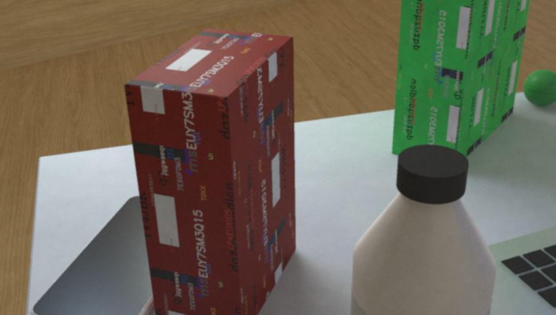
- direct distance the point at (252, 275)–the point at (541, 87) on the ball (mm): 441
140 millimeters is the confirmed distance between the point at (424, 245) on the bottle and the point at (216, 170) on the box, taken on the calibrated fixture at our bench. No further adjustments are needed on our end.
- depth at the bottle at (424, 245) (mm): 298
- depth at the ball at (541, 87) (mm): 740
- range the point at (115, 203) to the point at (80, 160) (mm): 95
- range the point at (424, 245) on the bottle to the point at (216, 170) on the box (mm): 140
